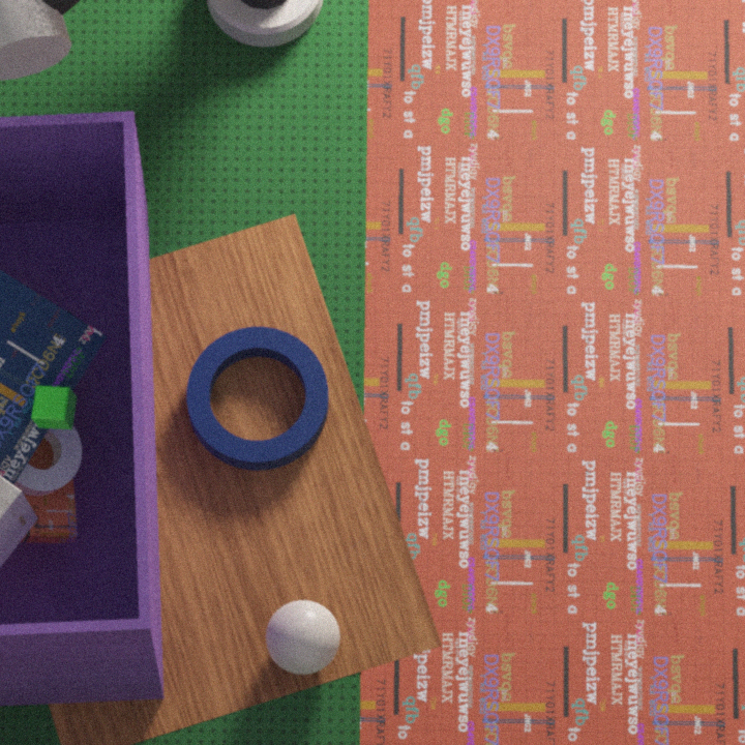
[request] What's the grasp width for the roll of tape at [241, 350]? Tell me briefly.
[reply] 0.11 m, roughly.
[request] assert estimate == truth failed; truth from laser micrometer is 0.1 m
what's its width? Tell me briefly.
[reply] 0.1 m wide.
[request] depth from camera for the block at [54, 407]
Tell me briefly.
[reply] It's 3.02 m away.
